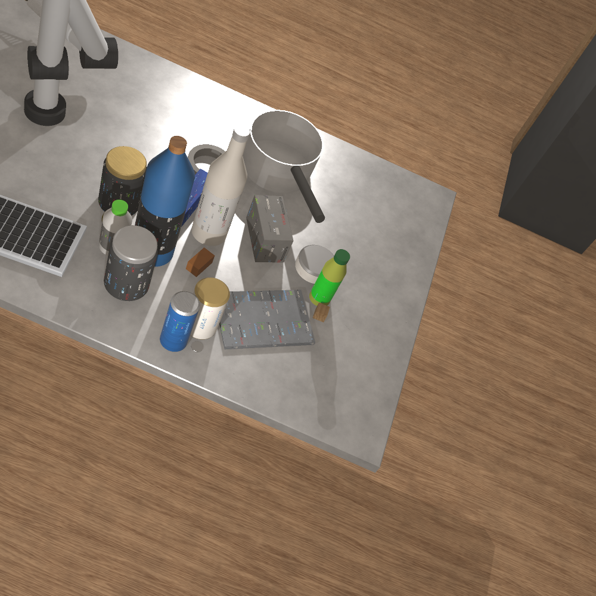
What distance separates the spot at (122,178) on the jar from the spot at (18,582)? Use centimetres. 95
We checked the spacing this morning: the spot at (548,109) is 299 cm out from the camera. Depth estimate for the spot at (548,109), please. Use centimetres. 299
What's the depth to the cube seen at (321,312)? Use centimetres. 170
